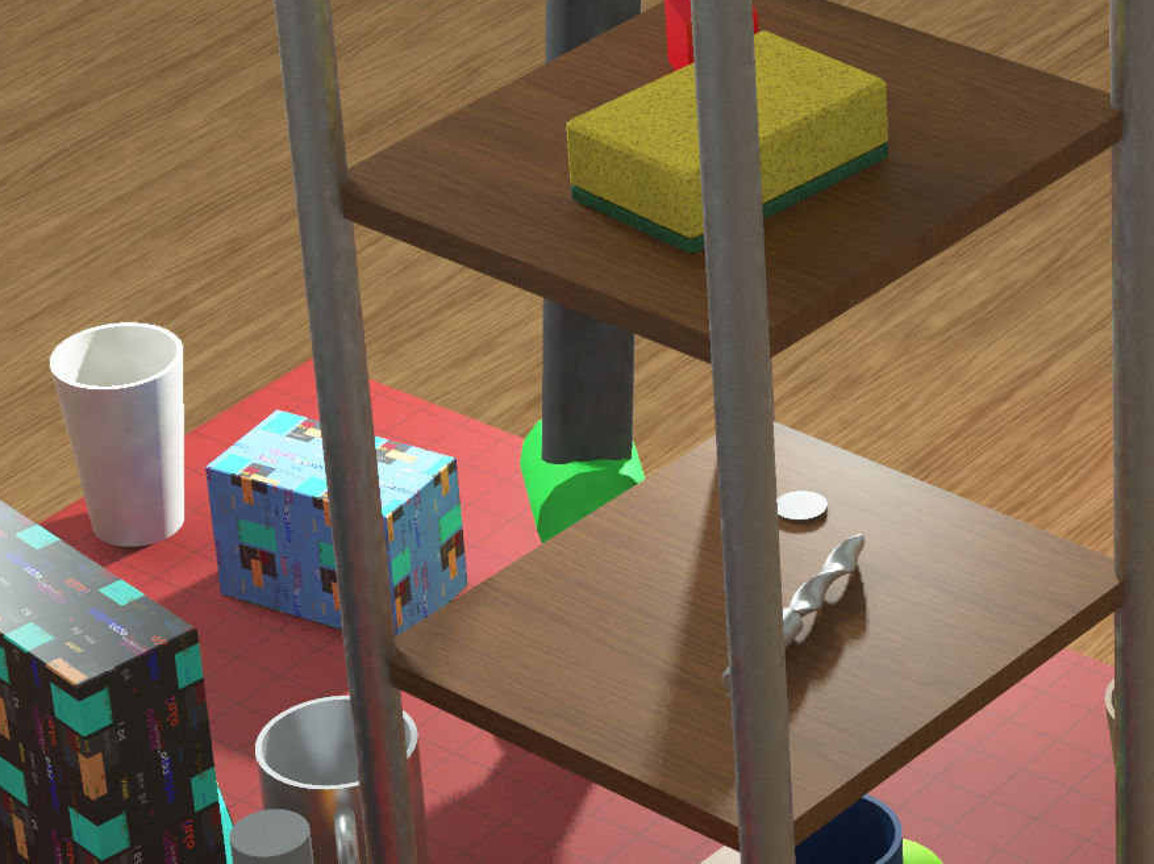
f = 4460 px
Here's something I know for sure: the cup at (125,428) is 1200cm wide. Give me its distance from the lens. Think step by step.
1200cm can't be right, so I'll go by the picture.
Real size ≈ 6.0 cm
Edge pixels: (68, 435), (181, 434)
Apparent size = √((181 − 68)² + (435 − 434)²) = 113 px
Distance from the camera = focal length × real size / apparent size = 4460 × 6.0 / 113 = 236.8 cm
